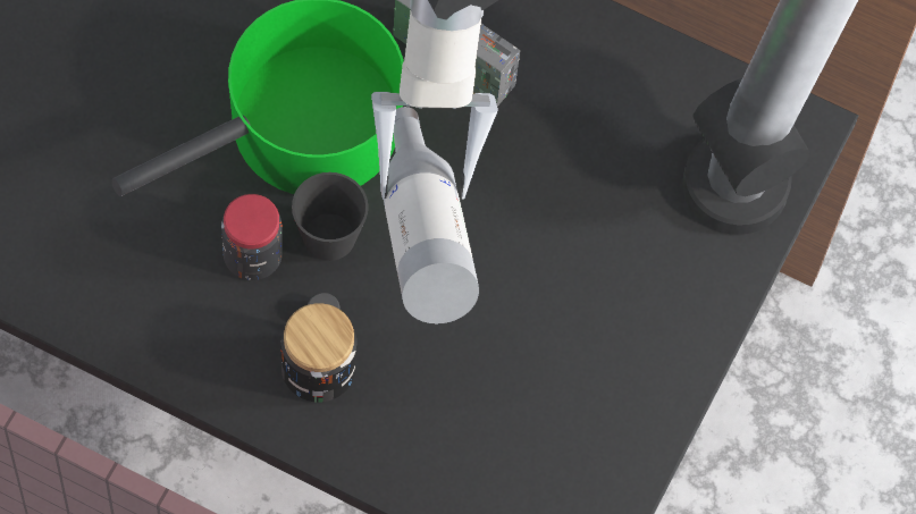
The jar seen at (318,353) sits 345 centimetres from the camera.
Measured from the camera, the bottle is 313 centimetres away.
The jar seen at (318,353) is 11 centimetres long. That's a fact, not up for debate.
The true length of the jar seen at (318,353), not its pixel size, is 11 centimetres.
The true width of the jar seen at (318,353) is 8 centimetres.
